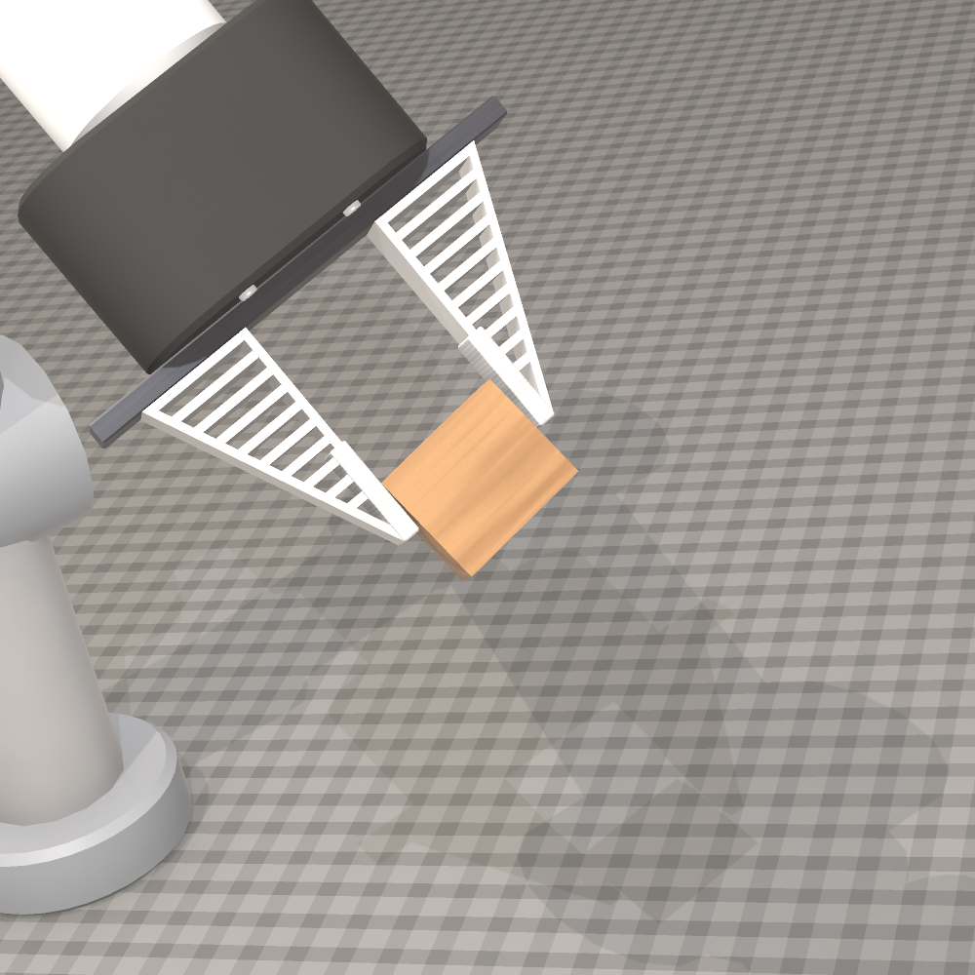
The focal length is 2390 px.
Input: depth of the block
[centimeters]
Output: 61 centimeters.
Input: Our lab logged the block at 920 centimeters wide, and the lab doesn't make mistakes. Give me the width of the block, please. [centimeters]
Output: 920 centimeters can't be right. It looks like about 4.1 centimeters.
